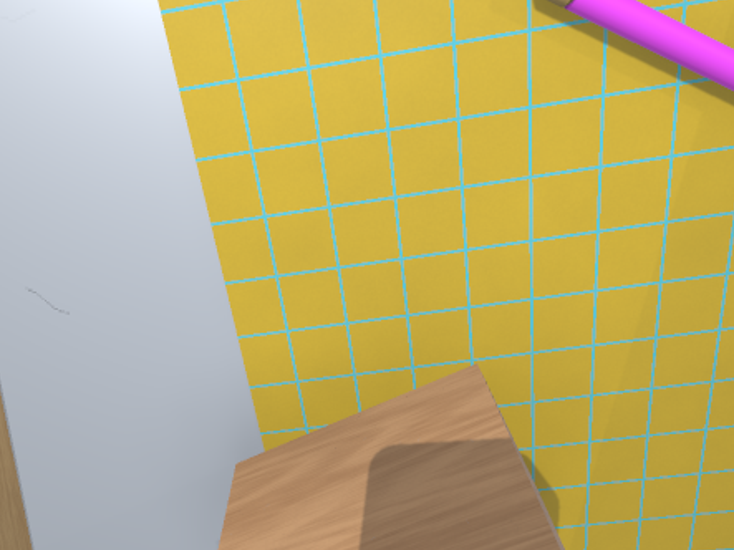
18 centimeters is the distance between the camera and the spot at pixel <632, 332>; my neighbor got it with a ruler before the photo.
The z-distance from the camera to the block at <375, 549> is 14 centimeters.
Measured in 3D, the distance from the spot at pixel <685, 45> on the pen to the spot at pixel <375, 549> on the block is 13 centimeters.
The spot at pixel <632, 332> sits 18 centimeters from the camera.
